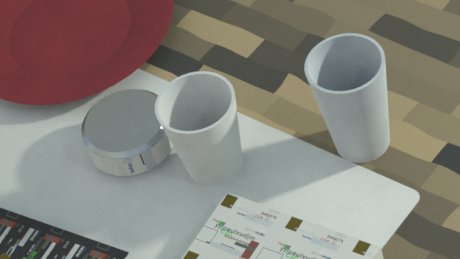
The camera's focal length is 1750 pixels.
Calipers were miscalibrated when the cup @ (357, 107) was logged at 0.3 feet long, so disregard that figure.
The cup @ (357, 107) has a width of 0.2 feet.
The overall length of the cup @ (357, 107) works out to 0.4 feet.
